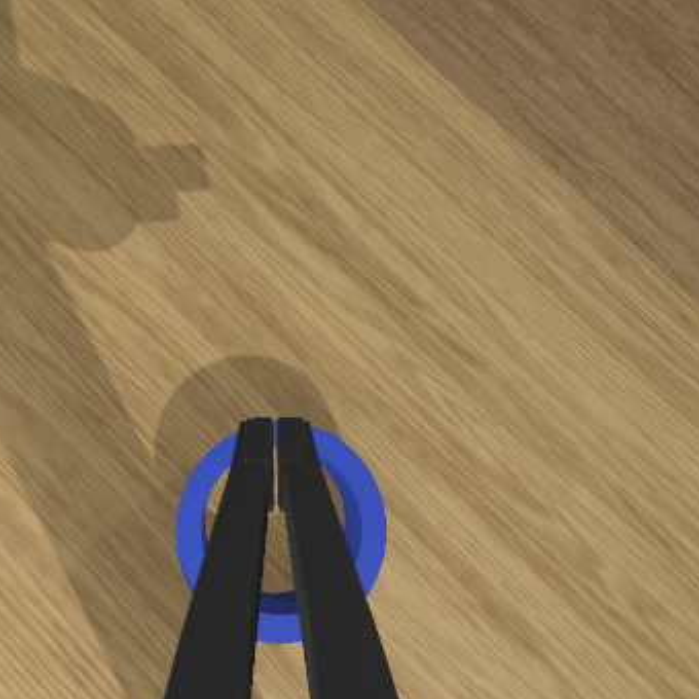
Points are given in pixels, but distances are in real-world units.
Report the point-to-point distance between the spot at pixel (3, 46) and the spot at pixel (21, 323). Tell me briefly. About 177 mm apart.
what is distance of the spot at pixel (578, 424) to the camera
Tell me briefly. Roughly 392 mm.
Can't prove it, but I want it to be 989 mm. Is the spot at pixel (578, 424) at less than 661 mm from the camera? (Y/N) Y
